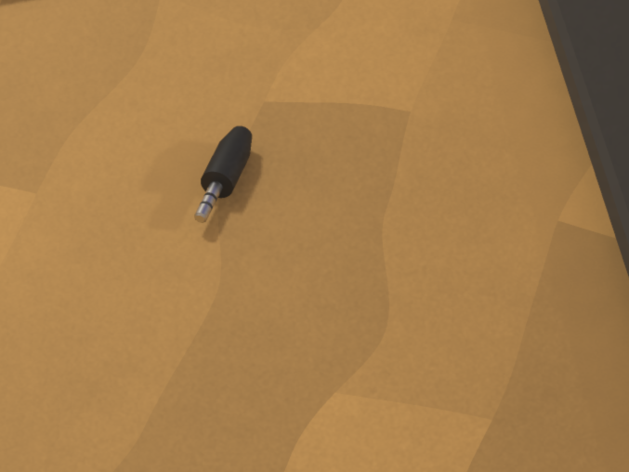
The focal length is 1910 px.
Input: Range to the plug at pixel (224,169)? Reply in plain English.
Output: I'd say 50.4 cm.
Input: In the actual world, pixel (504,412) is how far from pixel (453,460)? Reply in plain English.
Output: About 2 cm, straight-line.
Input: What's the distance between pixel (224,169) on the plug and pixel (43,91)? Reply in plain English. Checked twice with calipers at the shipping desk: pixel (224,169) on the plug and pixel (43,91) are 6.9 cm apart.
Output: I get 6.9 cm.
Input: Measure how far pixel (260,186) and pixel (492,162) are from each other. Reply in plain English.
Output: It comes to 6.3 cm.
